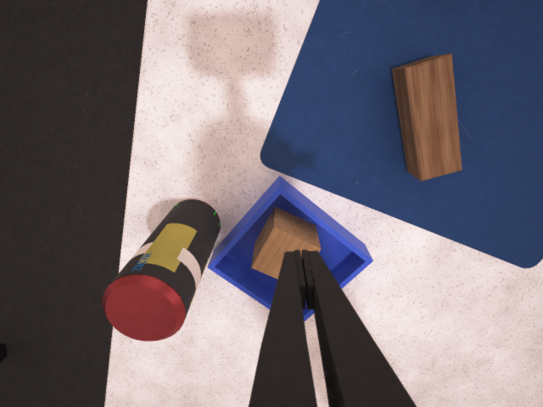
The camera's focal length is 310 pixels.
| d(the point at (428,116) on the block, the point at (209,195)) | 20.4 cm. |
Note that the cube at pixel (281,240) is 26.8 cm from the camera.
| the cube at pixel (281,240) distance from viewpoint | 26.8 cm. |
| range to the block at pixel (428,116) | 24.1 cm. |
